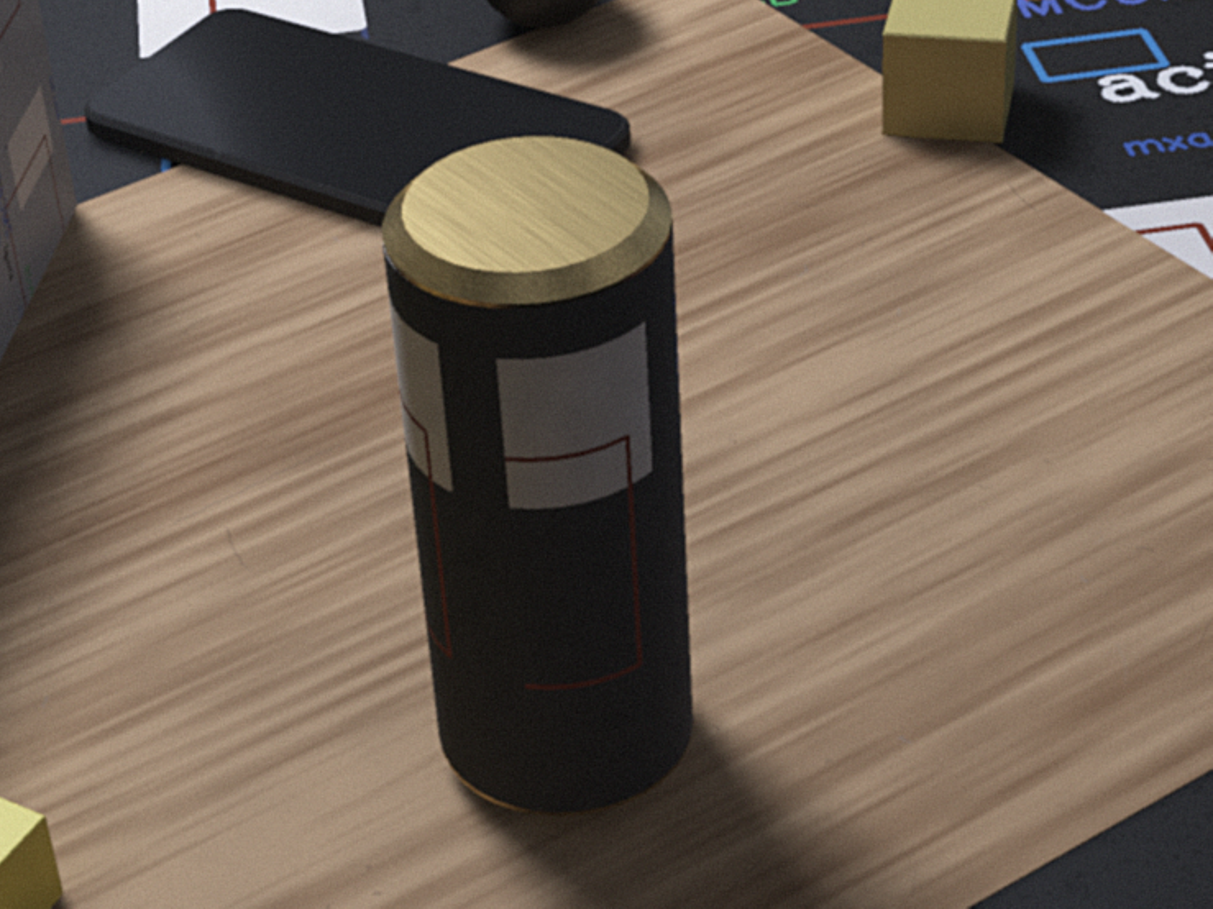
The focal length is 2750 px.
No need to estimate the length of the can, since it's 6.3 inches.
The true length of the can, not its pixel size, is 6.3 inches.
